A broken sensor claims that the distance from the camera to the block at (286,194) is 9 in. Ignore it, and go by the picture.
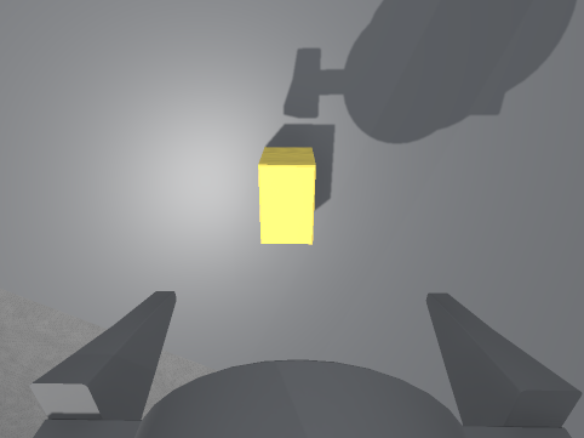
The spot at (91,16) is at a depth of 8 in.
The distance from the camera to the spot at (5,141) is 9 in.
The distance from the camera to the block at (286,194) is 7 in.
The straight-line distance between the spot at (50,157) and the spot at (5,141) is 1 in.
